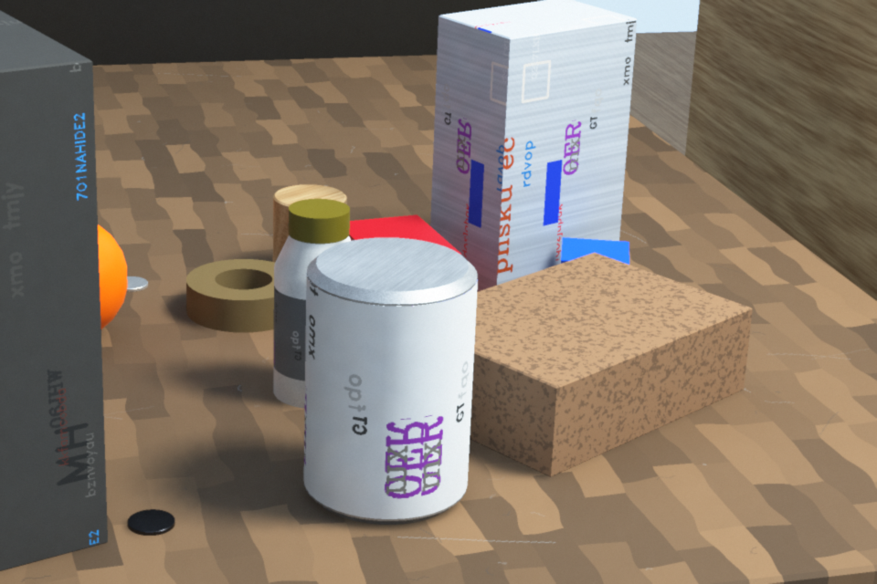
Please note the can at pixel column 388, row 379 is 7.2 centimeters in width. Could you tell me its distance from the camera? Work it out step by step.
Real span = 7.2 cm (given)
Opposite edges: (306, 379), (472, 382)
Apparent span = √((472 - 306)² + (382 - 379)²) = 166 px
Focal length ≈ 1820 px
Depth = focal length · real span / apparent span = 1820 · 7.2 / 166 = 78.9 cm
